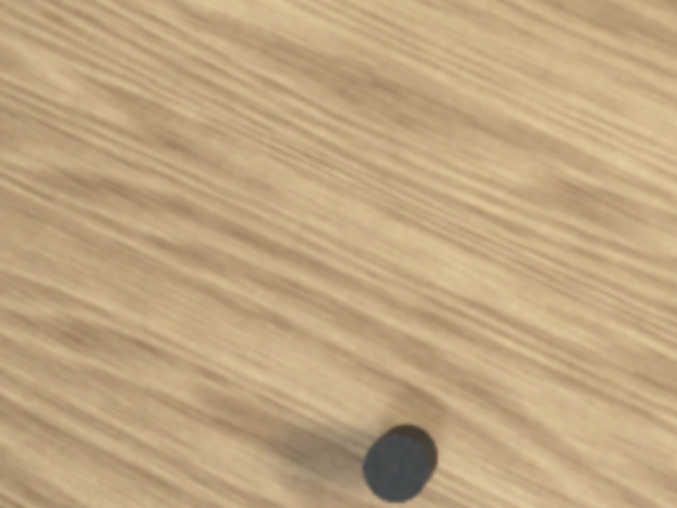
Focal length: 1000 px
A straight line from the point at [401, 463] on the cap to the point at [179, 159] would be 0.091 metres long.
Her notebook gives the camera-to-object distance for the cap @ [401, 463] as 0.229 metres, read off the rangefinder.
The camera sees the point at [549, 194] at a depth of 0.23 metres.
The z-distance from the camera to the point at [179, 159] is 0.254 metres.
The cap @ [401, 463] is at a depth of 0.229 metres.
